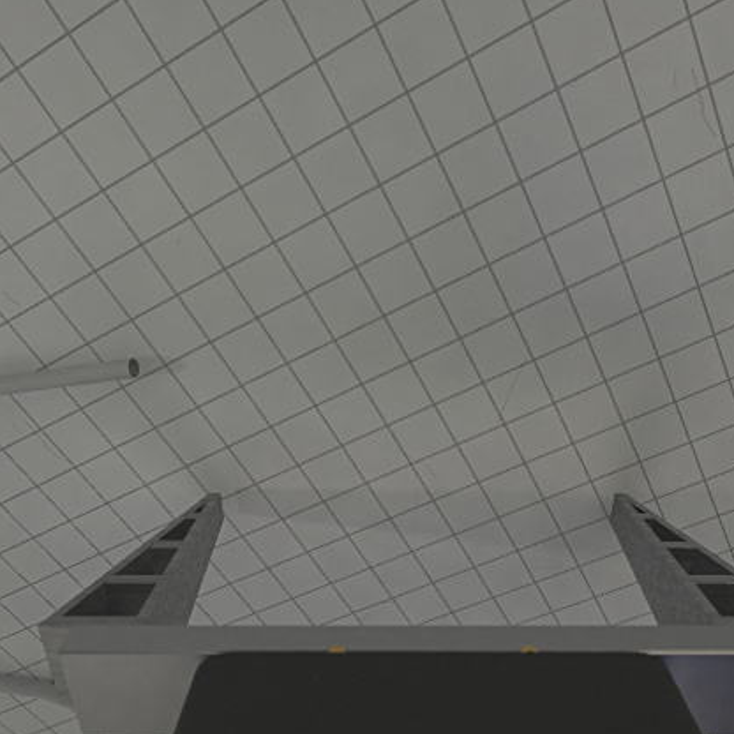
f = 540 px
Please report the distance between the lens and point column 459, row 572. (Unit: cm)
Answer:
16.3 cm
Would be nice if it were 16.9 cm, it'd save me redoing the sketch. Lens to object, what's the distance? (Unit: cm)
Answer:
16.3 cm
